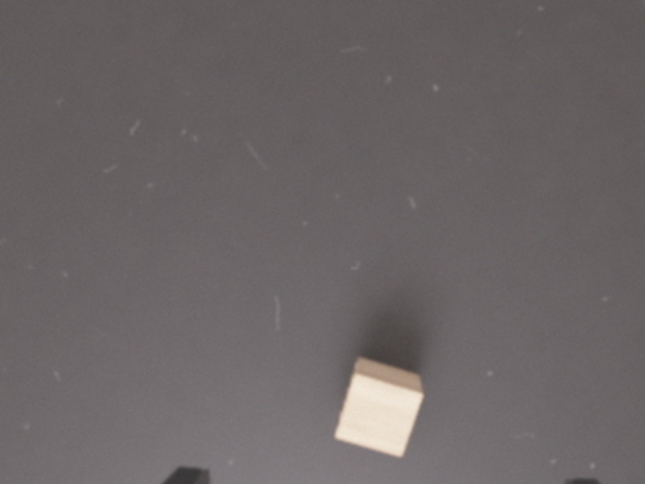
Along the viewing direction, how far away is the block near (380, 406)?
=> 28.1 cm
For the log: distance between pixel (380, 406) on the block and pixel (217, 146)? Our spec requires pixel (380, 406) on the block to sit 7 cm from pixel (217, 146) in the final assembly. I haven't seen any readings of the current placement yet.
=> 14.9 cm
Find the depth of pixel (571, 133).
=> 29.5 cm
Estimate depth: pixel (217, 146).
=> 31.3 cm
